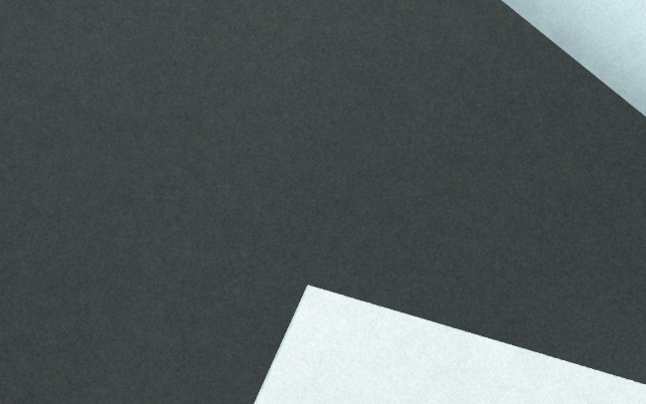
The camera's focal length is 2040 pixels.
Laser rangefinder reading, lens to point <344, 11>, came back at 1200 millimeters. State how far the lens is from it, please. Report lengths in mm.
1200 millimeters
